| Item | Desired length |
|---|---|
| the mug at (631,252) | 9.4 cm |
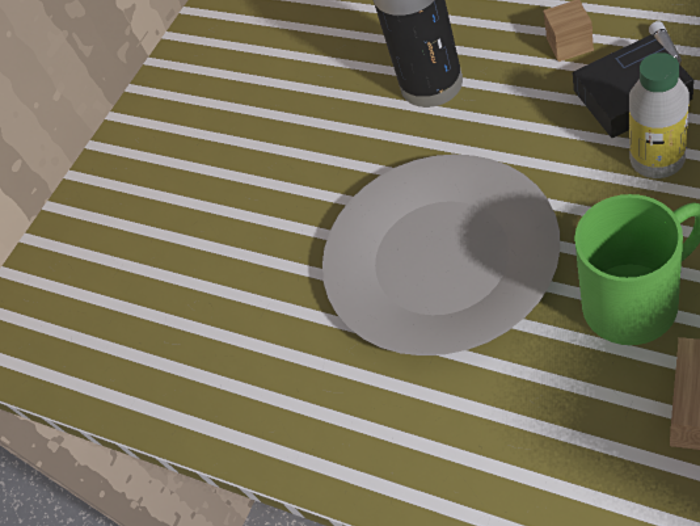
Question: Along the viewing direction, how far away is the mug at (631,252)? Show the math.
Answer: Actual size ≈ 11.4 cm
Edges: (625, 343), (646, 197)
Size in pixels = sqrt((646 - 625)^2 + (343 - 197)^2) = 148 px
Focal length ≈ 930 px
Distance = focal length * actual size / size in pixels = 930 * 11.4 / 148 = 71.6 cm
